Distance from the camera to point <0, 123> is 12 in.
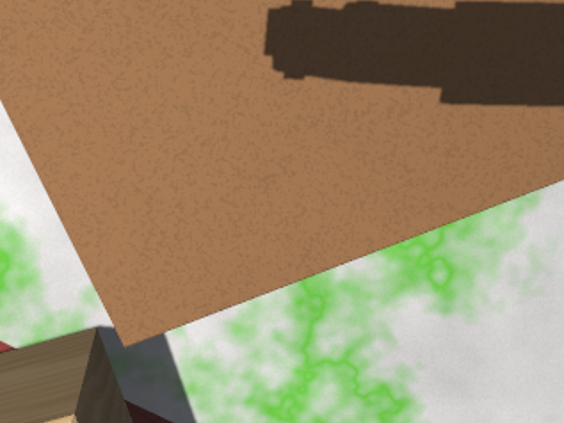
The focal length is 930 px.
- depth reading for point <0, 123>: 12 in
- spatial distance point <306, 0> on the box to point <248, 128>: 1.7 in
